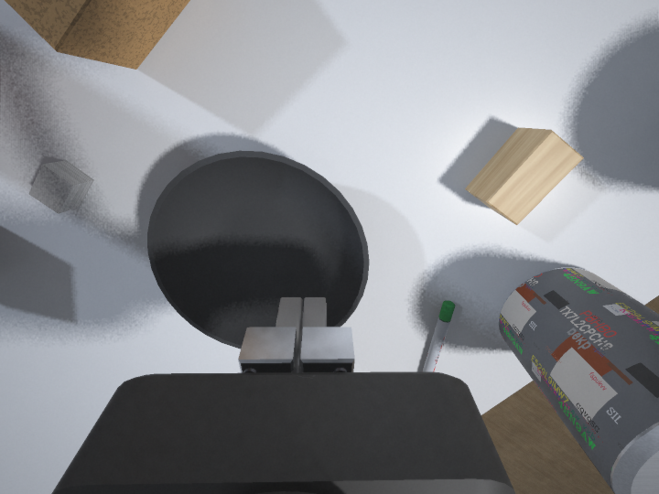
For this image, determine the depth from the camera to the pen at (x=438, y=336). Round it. 9 in
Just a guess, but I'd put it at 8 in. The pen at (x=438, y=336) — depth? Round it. 9 in
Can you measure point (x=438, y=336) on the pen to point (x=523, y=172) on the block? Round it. 5 in
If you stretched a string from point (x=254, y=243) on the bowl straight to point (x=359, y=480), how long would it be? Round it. 6 in
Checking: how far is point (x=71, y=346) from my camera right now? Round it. 10 in
